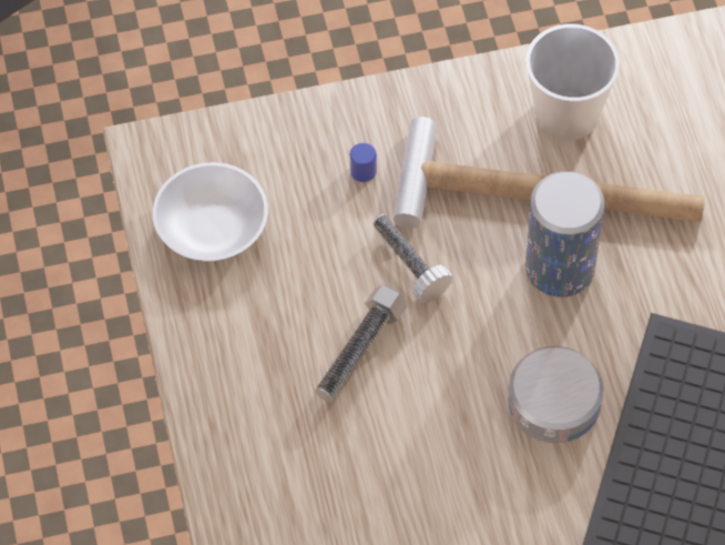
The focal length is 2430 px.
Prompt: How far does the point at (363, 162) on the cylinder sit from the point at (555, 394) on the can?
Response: ~0.3 m

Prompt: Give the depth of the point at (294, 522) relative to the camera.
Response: ~2.15 m

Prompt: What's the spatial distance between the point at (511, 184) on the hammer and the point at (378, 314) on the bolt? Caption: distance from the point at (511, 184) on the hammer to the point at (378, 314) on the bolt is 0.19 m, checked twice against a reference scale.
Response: 0.19 m

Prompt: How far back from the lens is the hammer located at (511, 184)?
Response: ~2.32 m

